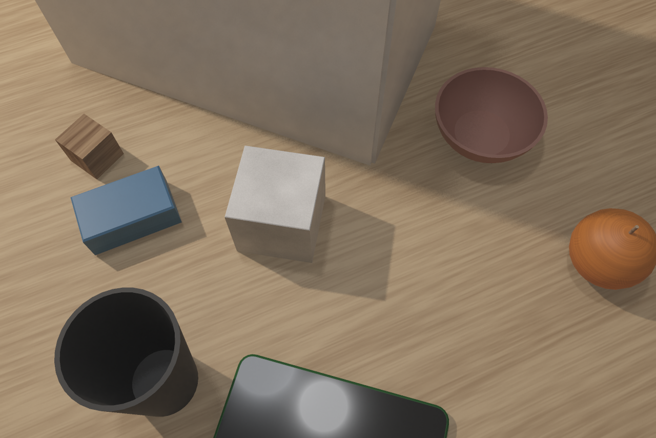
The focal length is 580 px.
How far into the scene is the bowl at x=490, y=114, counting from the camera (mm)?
Approximately 519 millimeters.
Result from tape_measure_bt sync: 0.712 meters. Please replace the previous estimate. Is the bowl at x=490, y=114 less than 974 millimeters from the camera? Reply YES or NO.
YES.
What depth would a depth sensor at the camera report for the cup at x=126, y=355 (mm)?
Approximately 549 millimeters.
